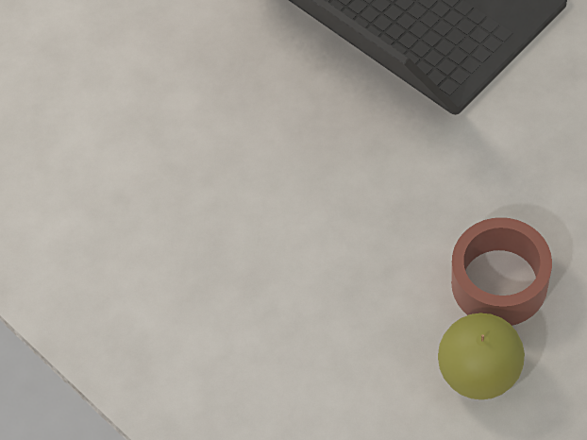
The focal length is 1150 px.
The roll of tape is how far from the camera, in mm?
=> I'd estimate 1180 millimeters.
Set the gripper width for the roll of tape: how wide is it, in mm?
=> That'd be about 97 millimeters.
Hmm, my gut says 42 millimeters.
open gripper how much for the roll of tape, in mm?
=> Around 97 millimeters, I'd say.
